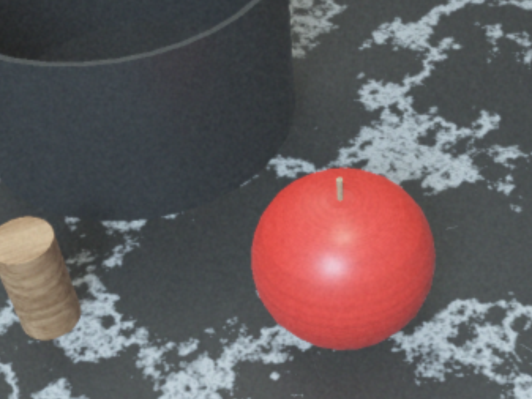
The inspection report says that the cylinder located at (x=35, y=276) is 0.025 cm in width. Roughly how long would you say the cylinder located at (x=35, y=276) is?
0.055 m.
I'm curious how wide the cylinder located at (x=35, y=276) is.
0.025 cm can't be right. It looks like about 0.025 m.
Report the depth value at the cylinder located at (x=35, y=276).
0.402 m.
